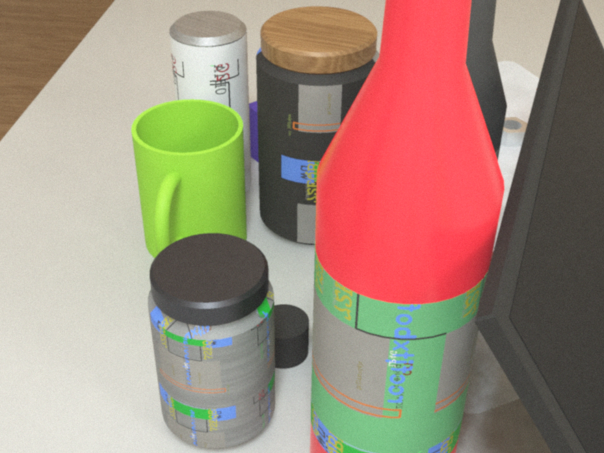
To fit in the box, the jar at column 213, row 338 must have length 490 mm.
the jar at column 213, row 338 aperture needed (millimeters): 61
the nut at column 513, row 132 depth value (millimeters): 726
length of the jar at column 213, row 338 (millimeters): 116
